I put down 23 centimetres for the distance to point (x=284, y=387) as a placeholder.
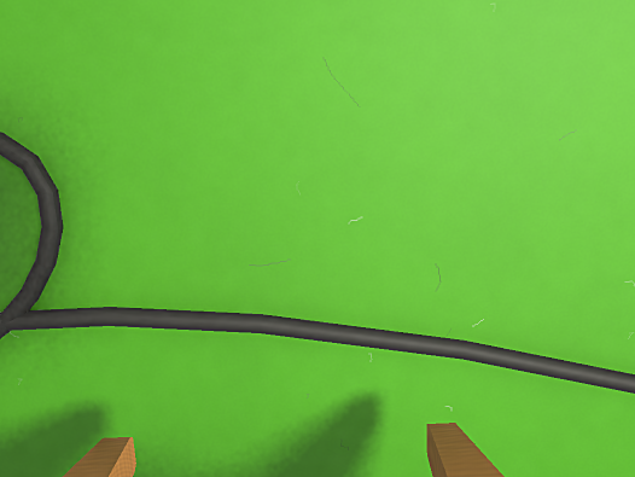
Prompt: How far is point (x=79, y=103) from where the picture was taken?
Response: 16.1 centimetres

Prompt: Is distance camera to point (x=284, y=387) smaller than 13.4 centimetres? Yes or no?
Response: no

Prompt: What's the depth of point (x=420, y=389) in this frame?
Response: 17.9 centimetres

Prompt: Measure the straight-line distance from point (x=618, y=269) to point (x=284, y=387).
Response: 9.8 centimetres

